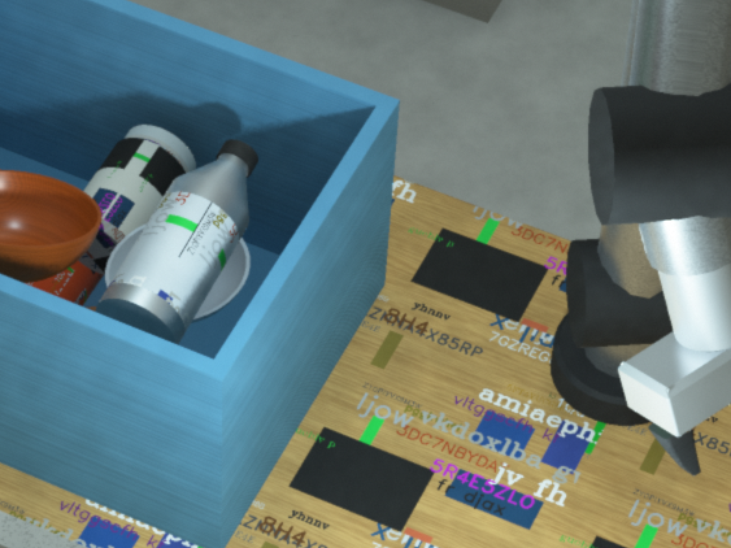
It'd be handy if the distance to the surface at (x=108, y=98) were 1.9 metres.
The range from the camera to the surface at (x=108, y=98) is 2.33 metres.
